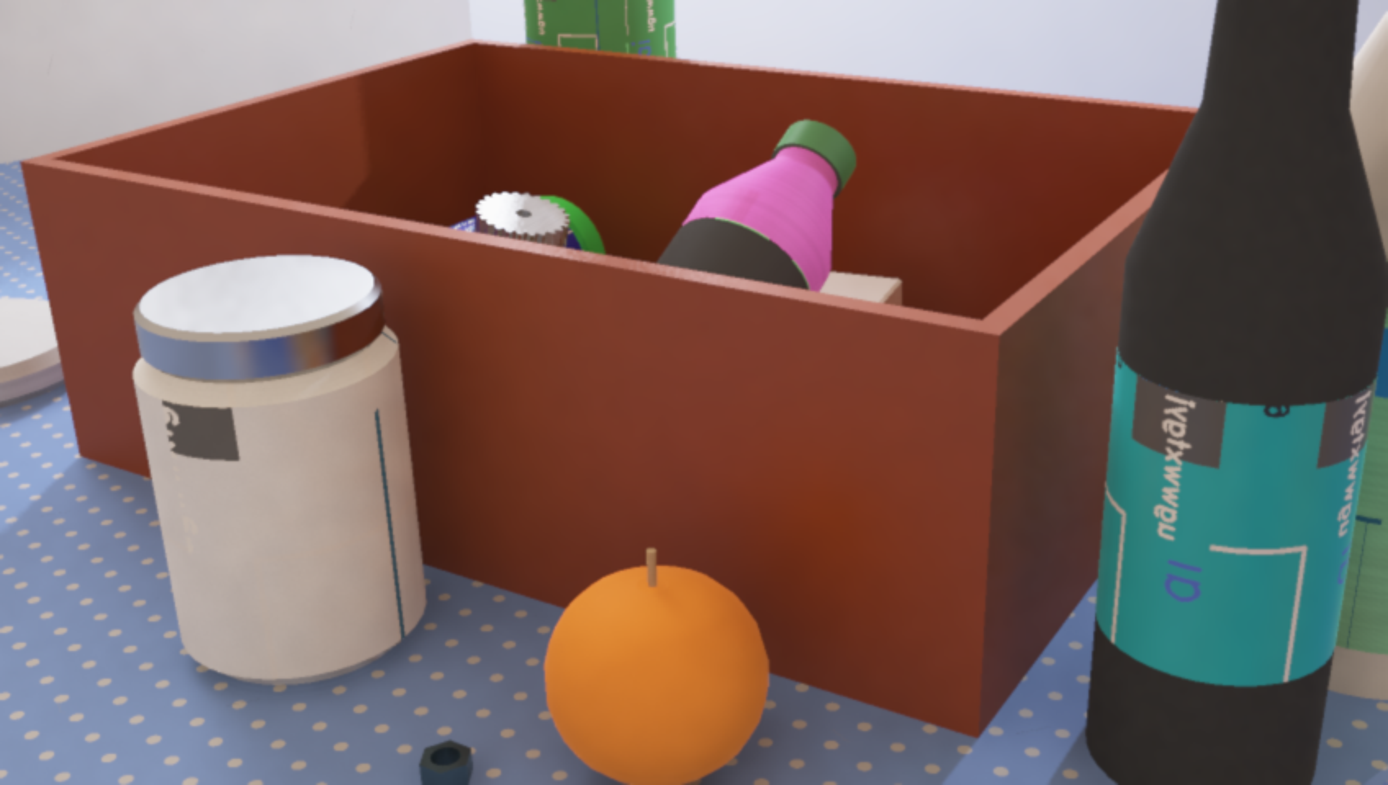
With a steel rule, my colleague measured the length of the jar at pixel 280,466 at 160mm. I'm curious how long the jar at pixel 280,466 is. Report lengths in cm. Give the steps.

Physical size = 16.0 cm, as given
Answer: 16.0 cm
